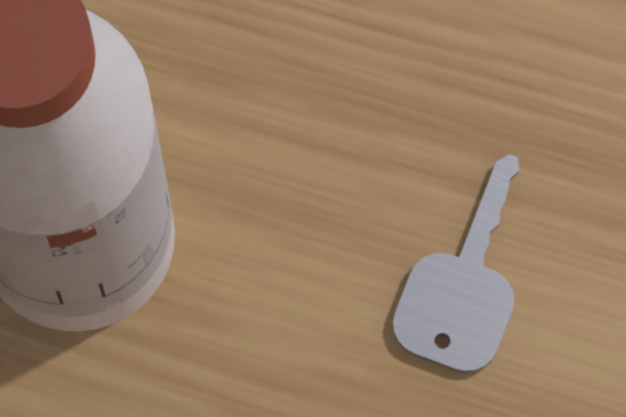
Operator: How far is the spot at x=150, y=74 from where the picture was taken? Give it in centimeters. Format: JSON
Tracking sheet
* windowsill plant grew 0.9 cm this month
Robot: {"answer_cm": 73.1}
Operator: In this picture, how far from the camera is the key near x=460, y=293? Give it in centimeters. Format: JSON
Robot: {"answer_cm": 71.2}
